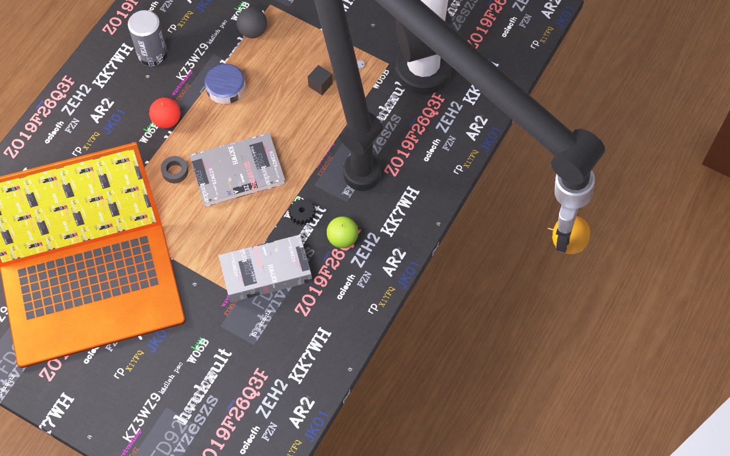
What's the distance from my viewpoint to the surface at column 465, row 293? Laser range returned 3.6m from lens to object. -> No need to estimate: it's 3.6m.
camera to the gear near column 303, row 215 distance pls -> The camera is 2.72m from the gear near column 303, row 215.
